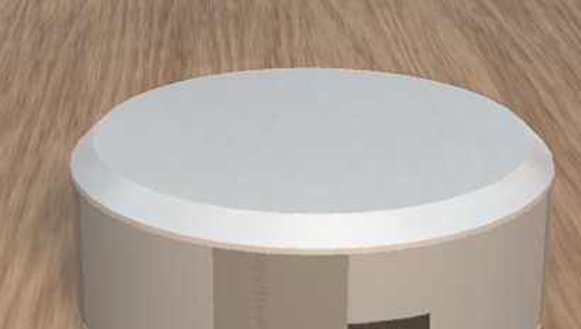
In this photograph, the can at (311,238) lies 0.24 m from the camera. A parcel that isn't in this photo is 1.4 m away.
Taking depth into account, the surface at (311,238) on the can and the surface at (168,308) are 0.03 m apart.
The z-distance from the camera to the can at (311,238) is 0.24 m.
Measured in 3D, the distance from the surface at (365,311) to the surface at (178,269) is 0.03 m.
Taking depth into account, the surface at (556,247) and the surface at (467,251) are 0.07 m apart.
